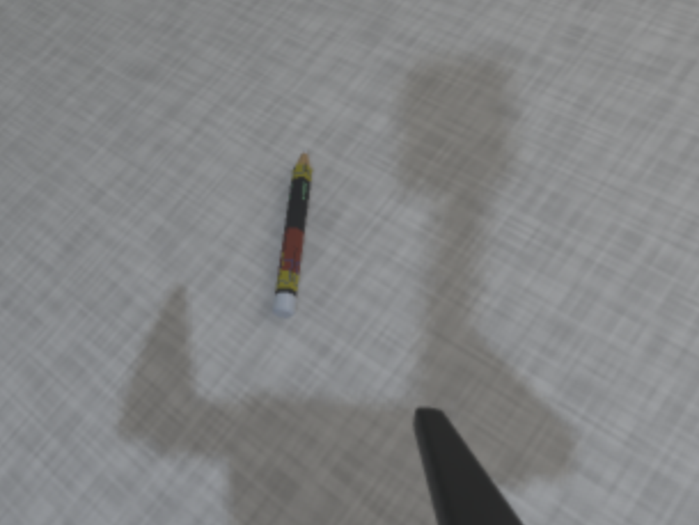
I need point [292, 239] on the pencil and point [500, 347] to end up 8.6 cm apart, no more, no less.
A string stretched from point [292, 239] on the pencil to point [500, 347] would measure 10.7 cm.
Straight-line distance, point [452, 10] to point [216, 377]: 24.4 cm.
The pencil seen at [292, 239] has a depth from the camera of 33 cm.
